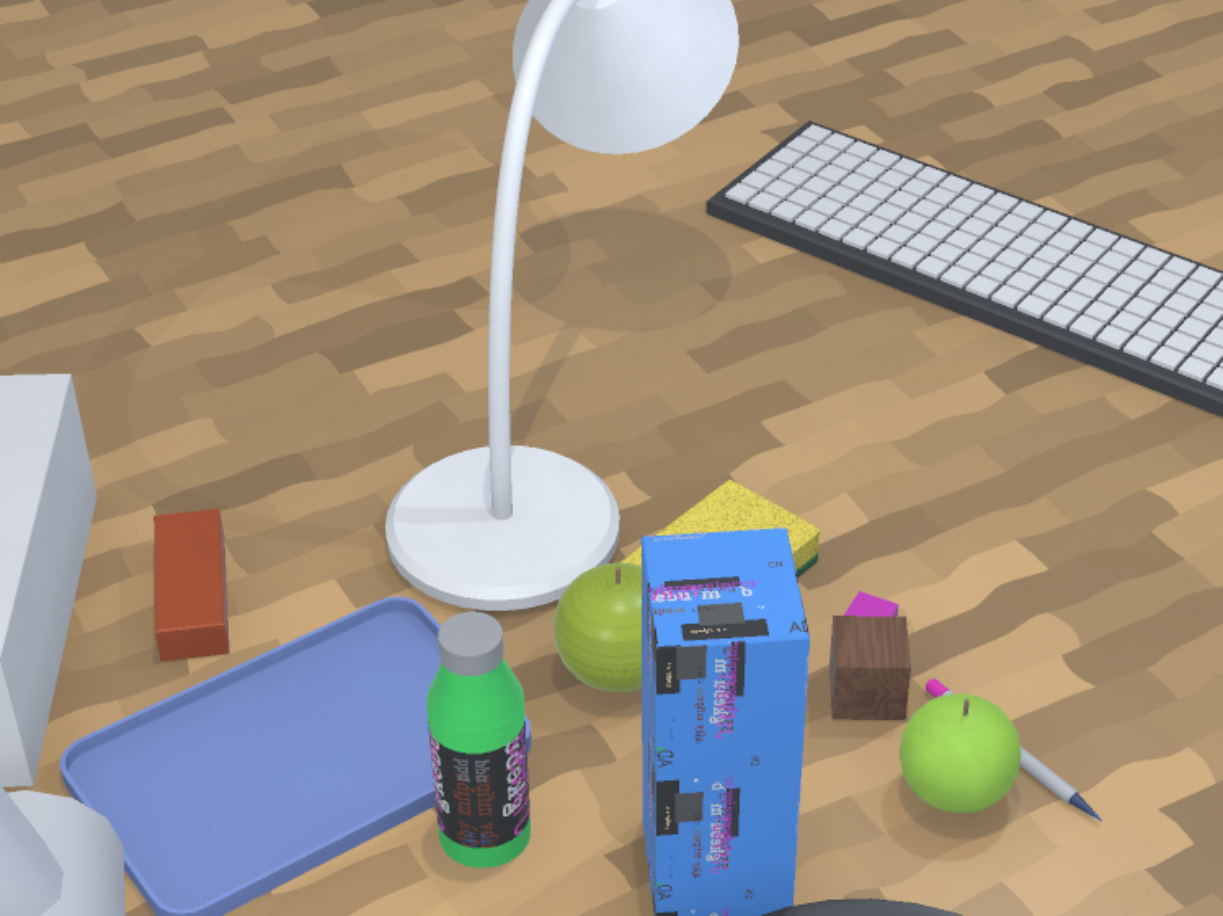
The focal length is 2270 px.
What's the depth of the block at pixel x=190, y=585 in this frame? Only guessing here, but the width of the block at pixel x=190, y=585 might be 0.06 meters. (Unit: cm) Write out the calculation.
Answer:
Real span ≈ 3.8 cm
Edge pixels: (155, 586), (225, 583)
Apparent span = √((225 − 155)² + (586 − 583)²) = 70 px
Depth = focal length × real span ÷ apparent span = 2270 × 3.8 ÷ 70 = 123.2 cm
